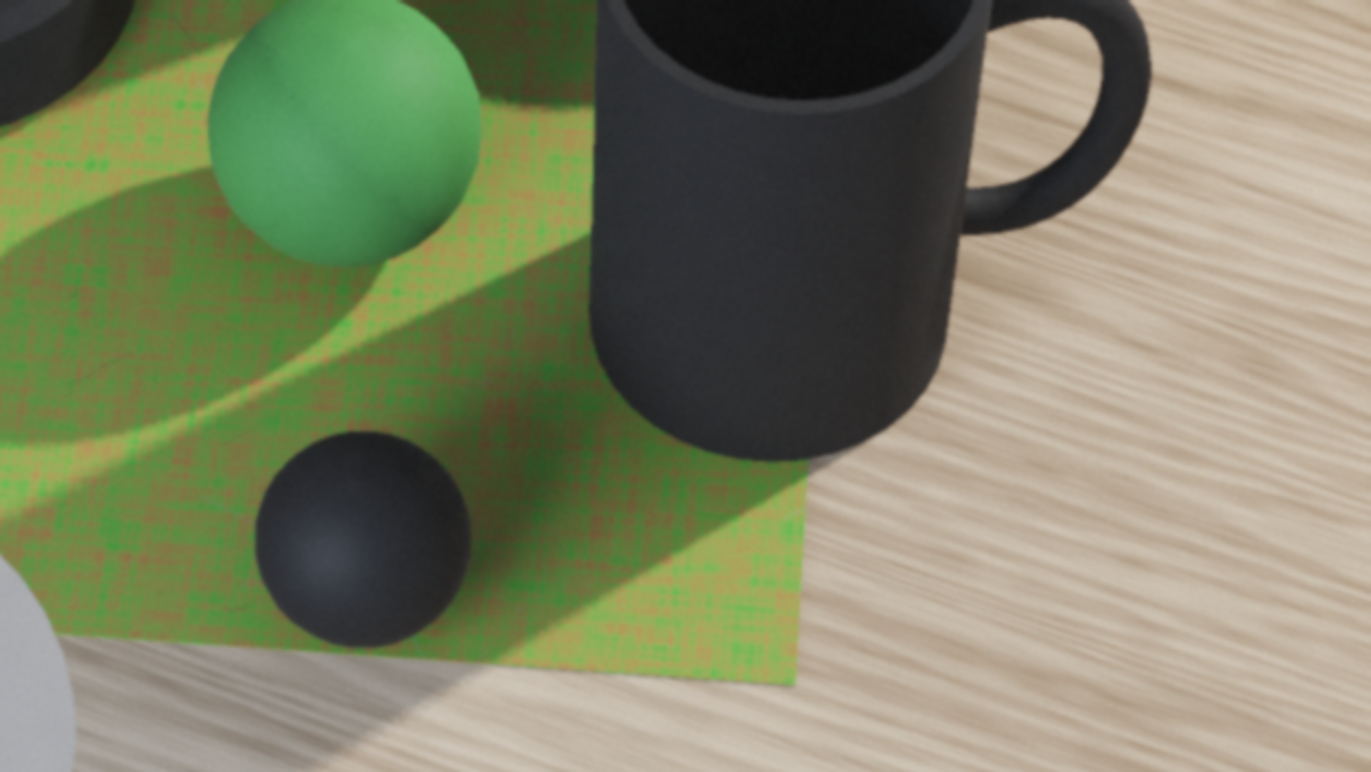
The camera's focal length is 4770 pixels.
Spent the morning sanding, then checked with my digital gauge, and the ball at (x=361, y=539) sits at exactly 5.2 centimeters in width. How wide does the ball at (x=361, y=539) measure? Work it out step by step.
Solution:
Real span = 5.2 cm (as stated)
Answer: 5.2 cm
